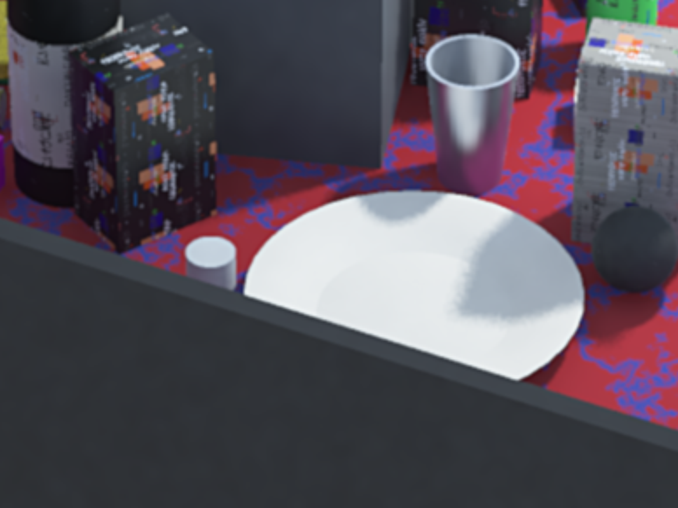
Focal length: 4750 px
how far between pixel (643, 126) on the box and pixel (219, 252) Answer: About 0.34m.
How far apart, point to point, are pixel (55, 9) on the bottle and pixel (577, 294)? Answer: Somewhere around 0.45m.
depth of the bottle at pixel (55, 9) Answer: Its depth is about 3.61m.
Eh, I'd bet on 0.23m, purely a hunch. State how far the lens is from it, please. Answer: 3.61m from the camera.
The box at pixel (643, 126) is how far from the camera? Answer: Roughly 3.61m from the viewpoint.
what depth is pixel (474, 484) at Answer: The camera is 3.2m from pixel (474, 484).
